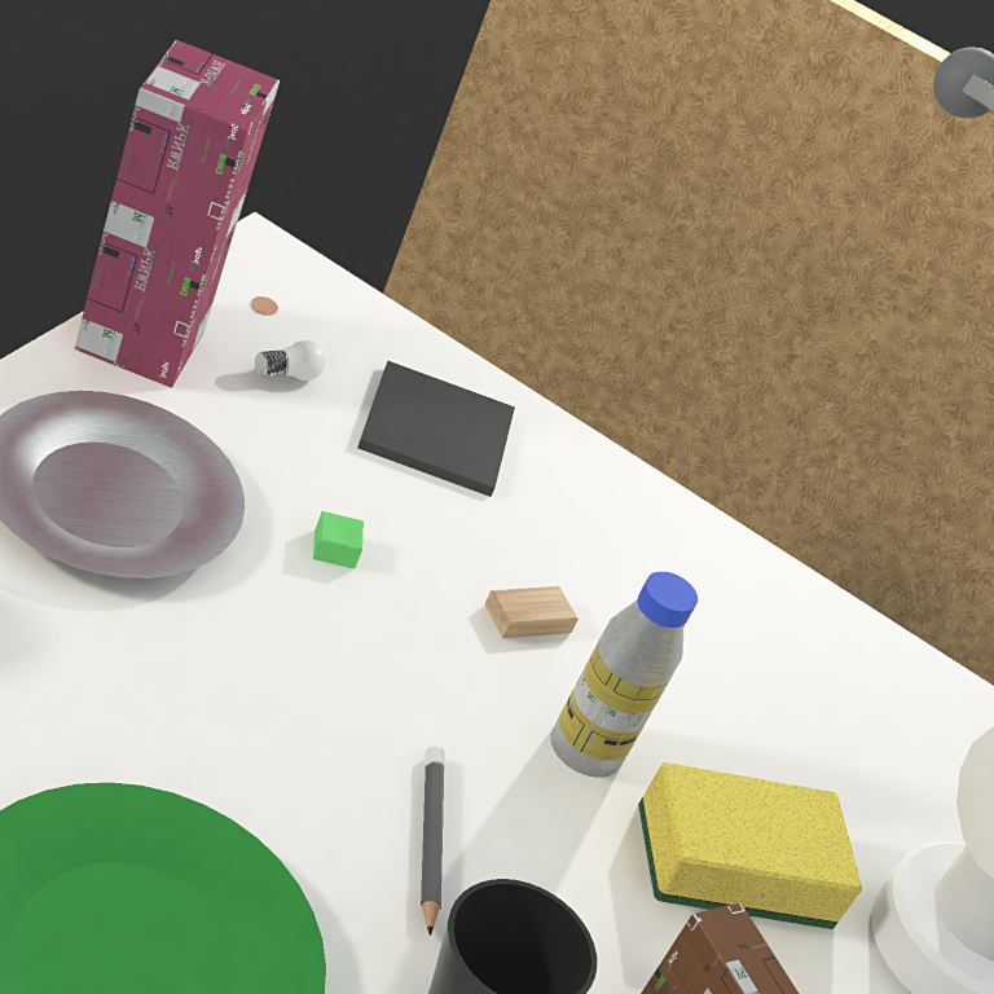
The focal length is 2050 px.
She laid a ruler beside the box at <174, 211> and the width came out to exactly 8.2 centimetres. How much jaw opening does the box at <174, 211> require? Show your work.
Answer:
Actual size = 8.2 cm (as stated)
There's nothing to calculate: the width is 8.2 cm.
